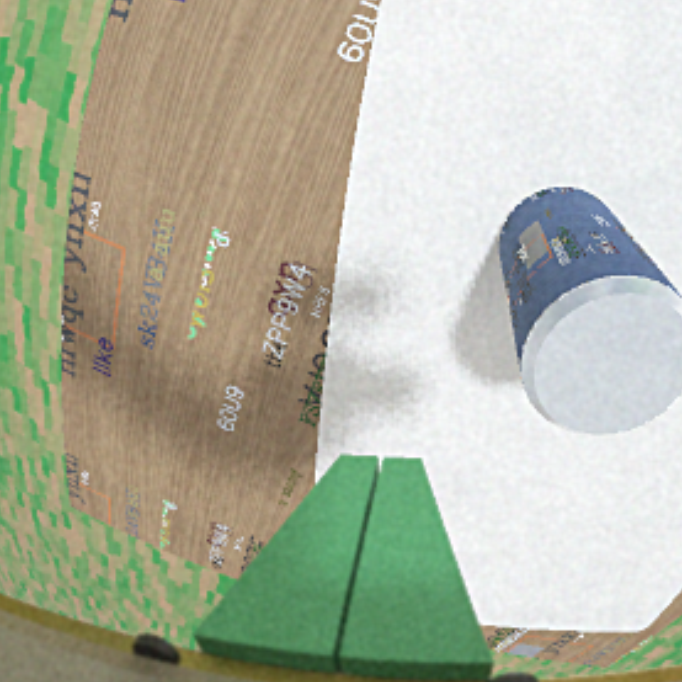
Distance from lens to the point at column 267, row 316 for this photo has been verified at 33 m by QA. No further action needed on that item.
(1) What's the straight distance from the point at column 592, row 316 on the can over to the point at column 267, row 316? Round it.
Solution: approximately 21cm
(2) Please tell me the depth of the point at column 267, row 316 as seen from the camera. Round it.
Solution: Roughly 33cm. The 33 m figure must have the wrong number or unit.
